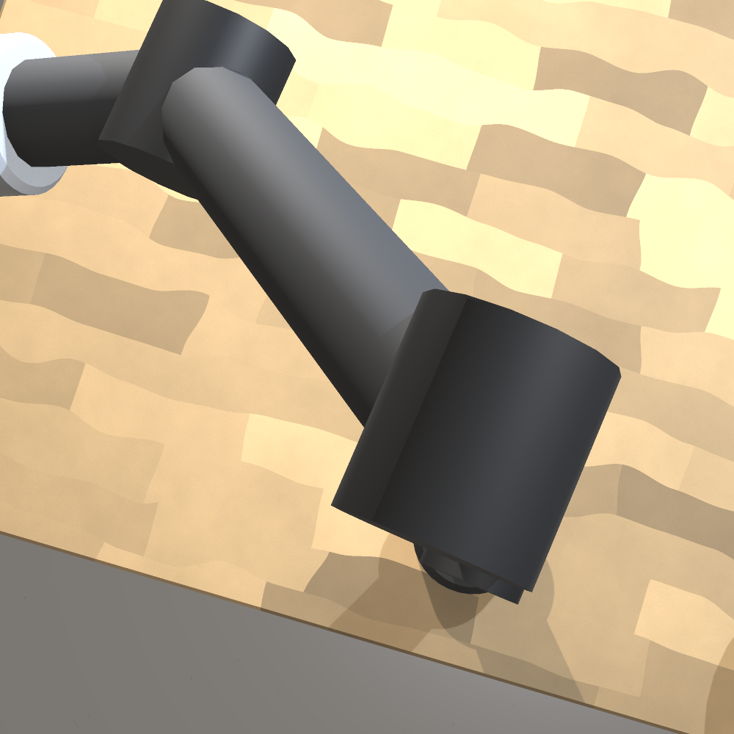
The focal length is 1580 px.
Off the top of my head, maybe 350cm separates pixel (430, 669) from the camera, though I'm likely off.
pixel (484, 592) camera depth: 91.8cm
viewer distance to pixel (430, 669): 180.9cm
